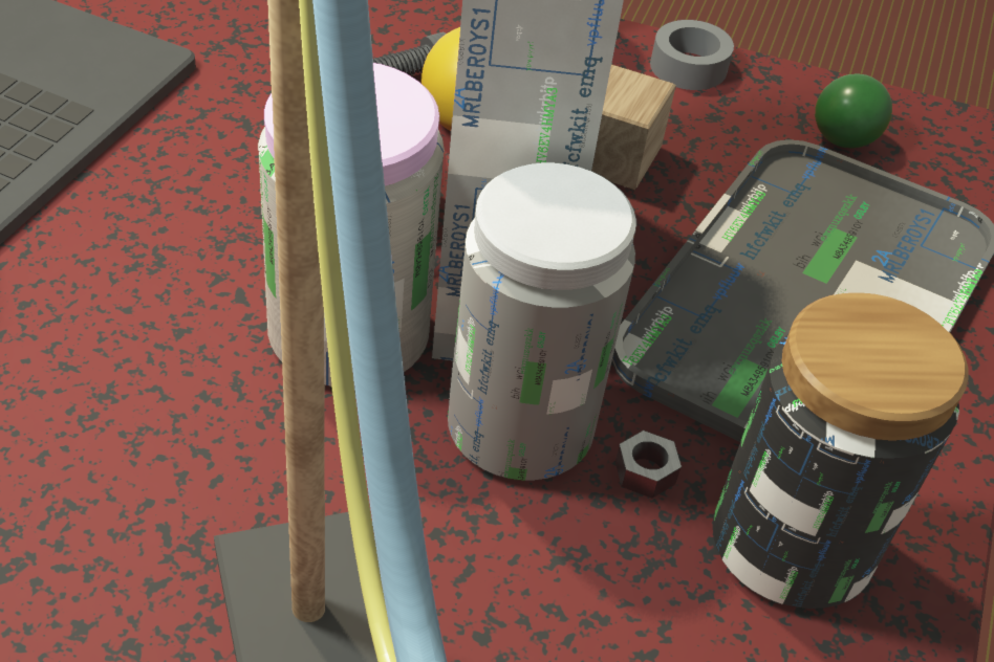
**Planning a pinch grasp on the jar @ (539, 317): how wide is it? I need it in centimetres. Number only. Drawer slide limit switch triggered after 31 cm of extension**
7

